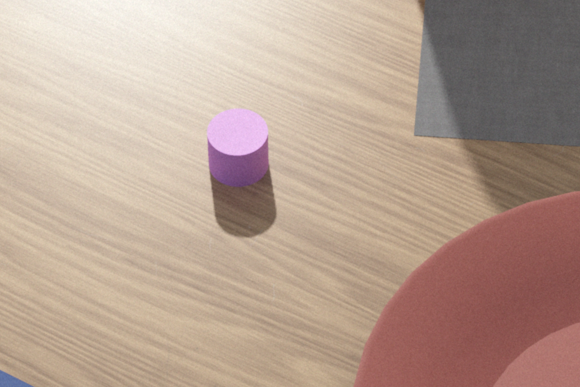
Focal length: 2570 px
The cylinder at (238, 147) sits 1033 mm from the camera.
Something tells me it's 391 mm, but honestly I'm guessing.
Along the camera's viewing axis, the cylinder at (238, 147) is 1033 mm out.
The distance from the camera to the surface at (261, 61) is 1089 mm.
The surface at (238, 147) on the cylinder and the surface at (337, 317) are 82 mm apart.
